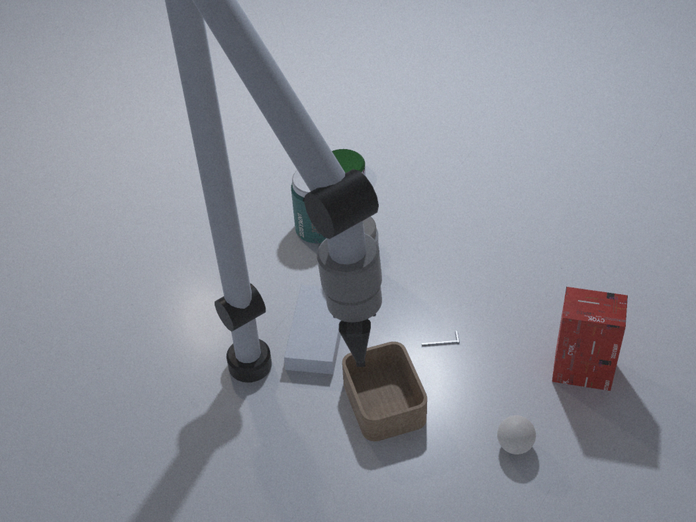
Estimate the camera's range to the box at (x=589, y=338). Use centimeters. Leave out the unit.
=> 159
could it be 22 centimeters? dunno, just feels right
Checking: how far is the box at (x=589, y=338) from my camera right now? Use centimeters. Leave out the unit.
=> 159
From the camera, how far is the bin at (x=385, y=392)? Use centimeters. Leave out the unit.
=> 168
